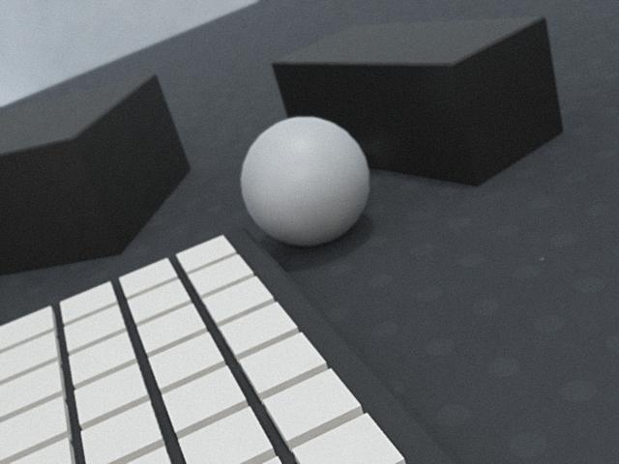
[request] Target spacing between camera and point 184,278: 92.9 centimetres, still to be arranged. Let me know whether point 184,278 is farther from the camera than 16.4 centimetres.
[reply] yes
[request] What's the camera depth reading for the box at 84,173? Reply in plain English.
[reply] Seen from the camera, the box at 84,173 lies at a depth of 29.7 centimetres.
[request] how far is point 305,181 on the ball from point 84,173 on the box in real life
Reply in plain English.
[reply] Straight-line distance, point 84,173 on the box to point 305,181 on the ball: 10 centimetres.
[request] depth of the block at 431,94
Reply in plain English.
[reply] The camera is separated from the block at 431,94 by 27 centimetres.
